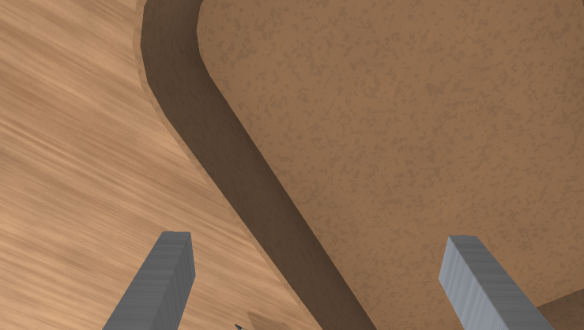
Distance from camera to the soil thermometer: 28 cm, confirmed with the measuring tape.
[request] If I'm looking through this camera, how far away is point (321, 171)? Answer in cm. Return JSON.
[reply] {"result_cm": 22.1}
